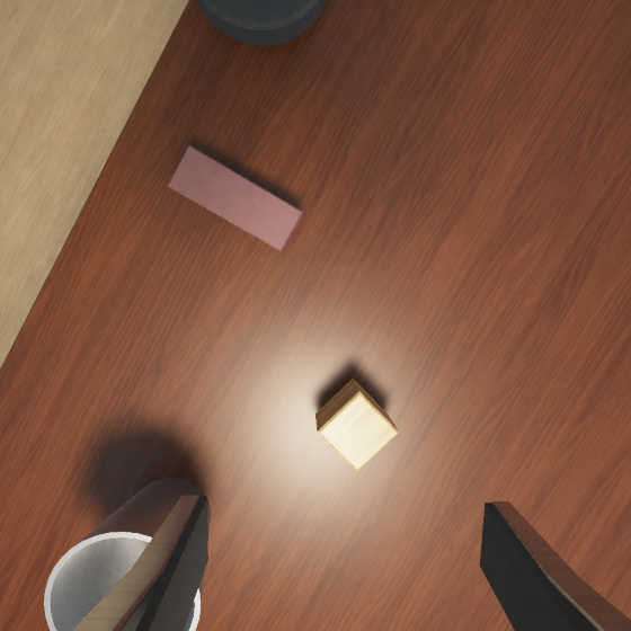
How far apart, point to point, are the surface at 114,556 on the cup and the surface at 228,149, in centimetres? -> They're about 27 cm apart.
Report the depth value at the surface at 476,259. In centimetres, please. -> Close to 28.6 cm.
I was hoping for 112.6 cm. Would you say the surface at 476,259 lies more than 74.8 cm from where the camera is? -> No.
